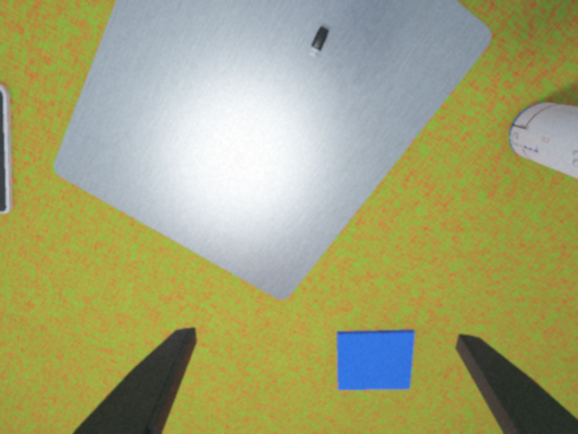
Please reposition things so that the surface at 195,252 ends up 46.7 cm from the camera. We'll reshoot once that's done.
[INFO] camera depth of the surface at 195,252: 41.4 cm
